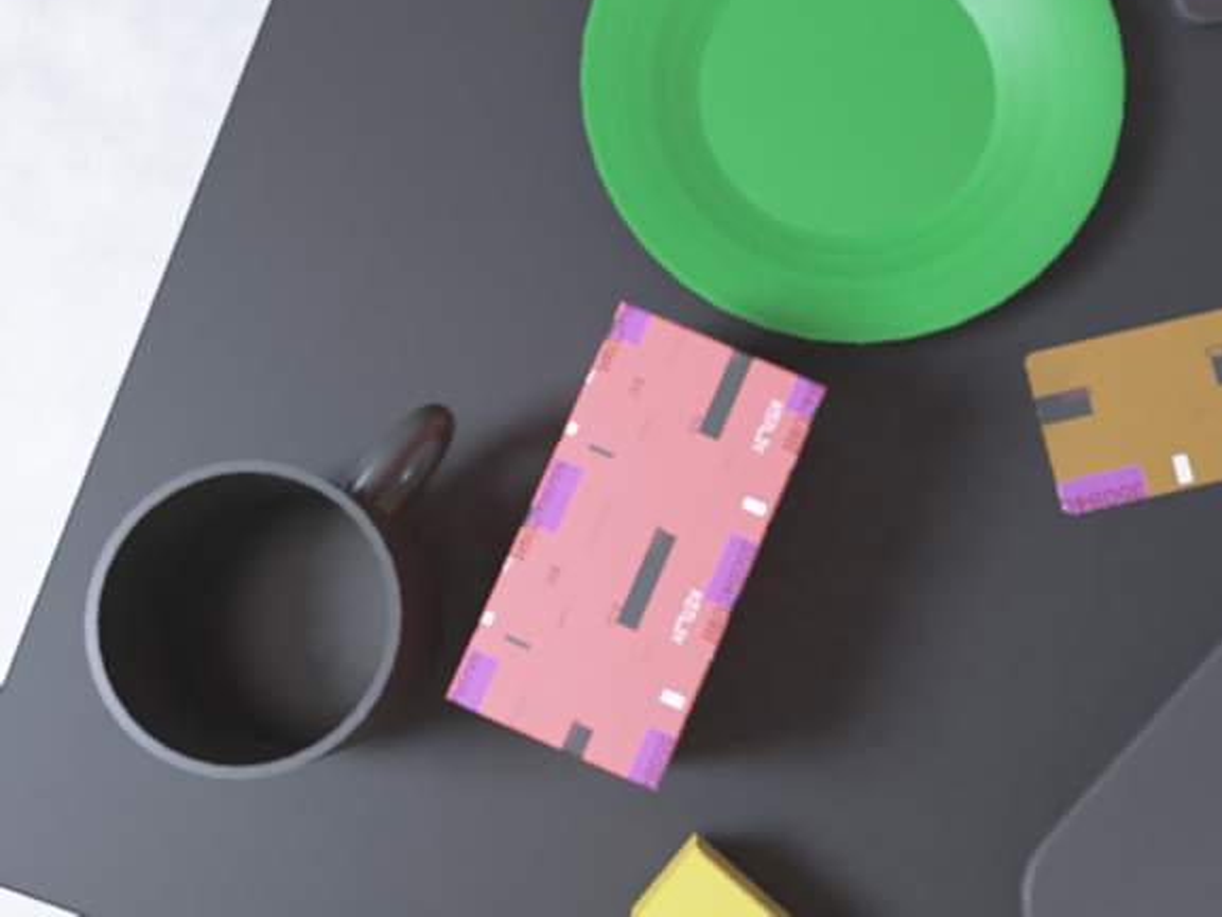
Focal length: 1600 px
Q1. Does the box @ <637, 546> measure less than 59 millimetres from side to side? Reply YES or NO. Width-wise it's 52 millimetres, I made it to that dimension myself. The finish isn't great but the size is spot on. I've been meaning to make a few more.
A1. YES

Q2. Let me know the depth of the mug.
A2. around 433 millimetres

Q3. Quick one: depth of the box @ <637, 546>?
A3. around 374 millimetres

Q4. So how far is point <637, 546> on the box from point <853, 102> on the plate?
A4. around 153 millimetres

